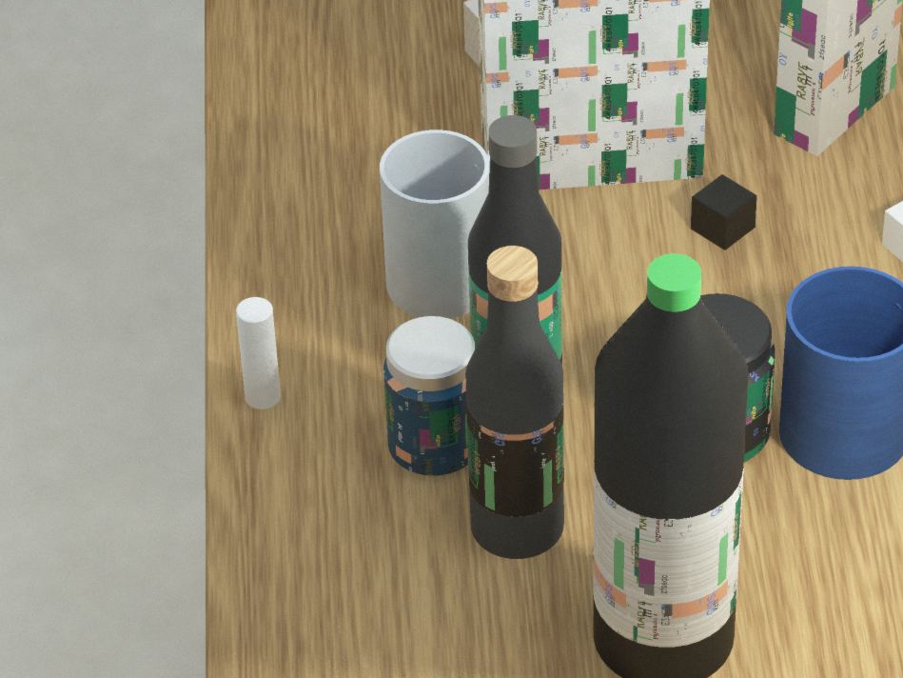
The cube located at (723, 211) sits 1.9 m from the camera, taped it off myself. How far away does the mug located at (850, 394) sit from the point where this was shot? The camera is 1.74 m from the mug located at (850, 394).
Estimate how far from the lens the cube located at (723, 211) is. That's 1.9 m.
